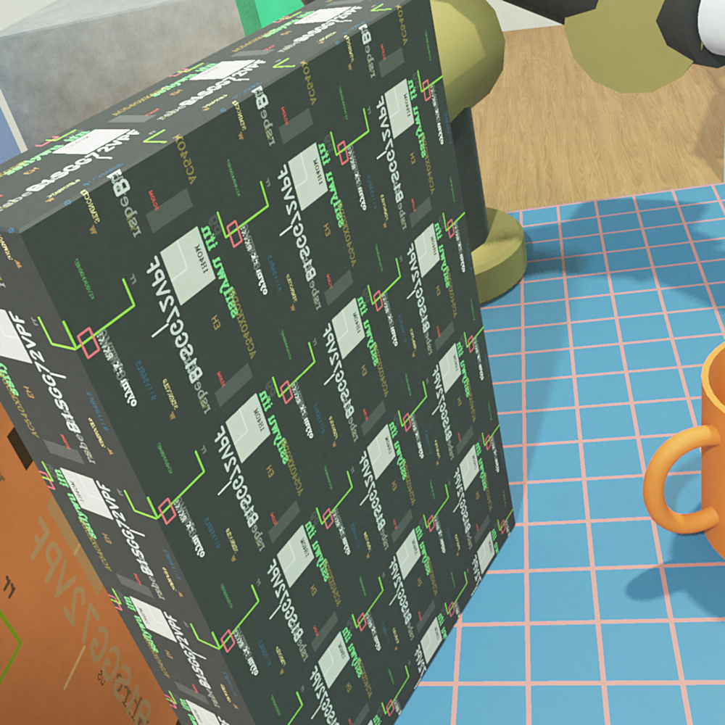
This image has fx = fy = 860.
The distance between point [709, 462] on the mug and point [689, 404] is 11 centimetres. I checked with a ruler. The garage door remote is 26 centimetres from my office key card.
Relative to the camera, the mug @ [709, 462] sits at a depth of 36 centimetres.
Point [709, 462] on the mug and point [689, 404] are 11 centimetres apart.
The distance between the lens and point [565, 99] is 241 centimetres.
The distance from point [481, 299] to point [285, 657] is 36 centimetres.
